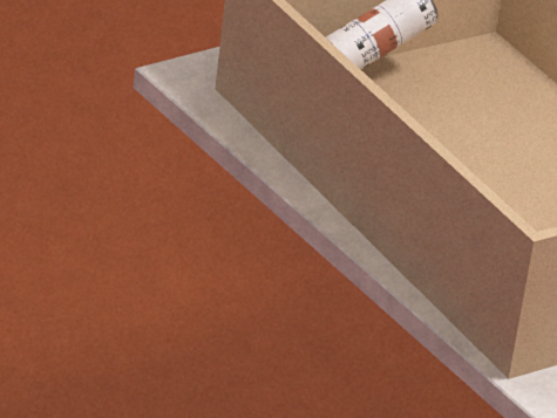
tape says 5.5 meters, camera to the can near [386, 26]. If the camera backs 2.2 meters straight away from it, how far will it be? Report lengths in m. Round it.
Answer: 7.7 meters
